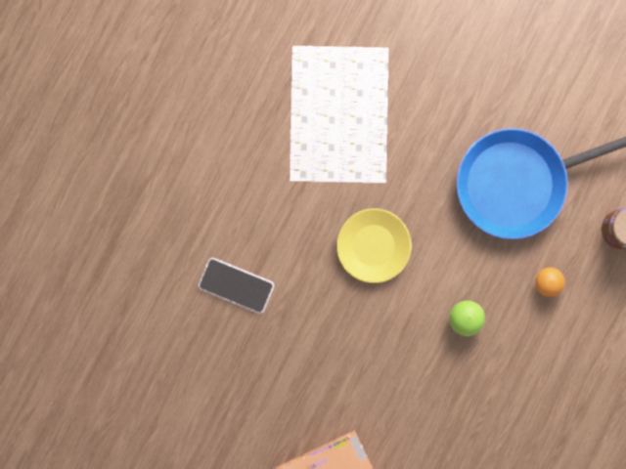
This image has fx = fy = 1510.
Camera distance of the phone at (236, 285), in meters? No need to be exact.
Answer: Around 3.3 m
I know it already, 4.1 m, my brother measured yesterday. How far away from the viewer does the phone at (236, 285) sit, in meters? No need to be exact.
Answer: 4.1 m
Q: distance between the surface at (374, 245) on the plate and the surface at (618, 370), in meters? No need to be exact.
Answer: Around 0.7 m
